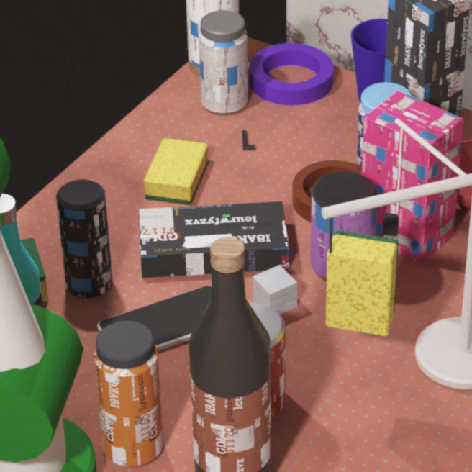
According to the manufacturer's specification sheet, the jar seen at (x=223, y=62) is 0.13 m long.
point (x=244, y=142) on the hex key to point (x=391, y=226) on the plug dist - 0.35 m
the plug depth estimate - 1.78 m
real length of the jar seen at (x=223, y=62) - 0.13 m
